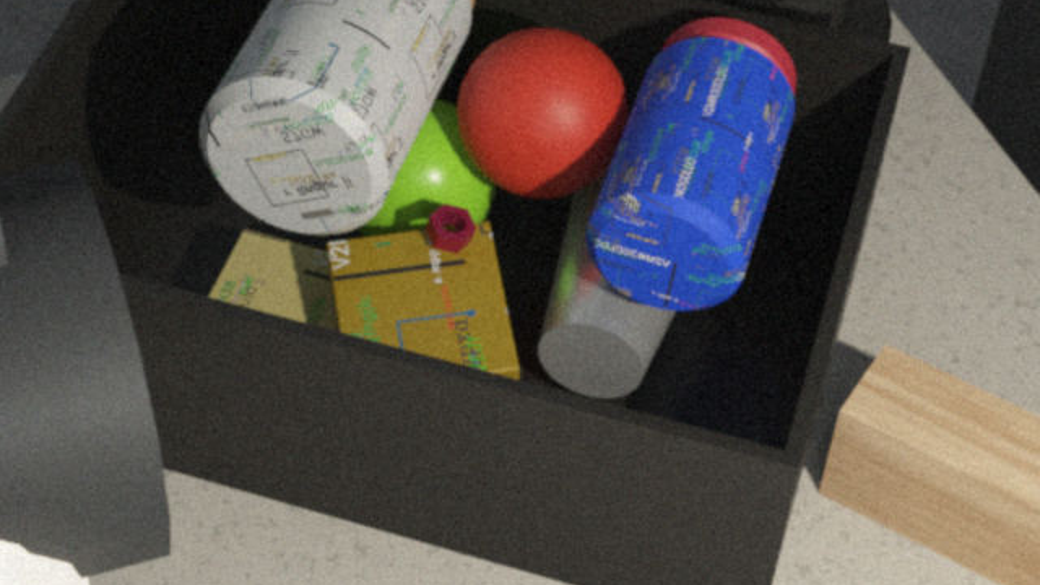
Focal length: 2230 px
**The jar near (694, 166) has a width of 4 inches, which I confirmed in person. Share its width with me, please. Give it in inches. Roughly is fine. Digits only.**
4

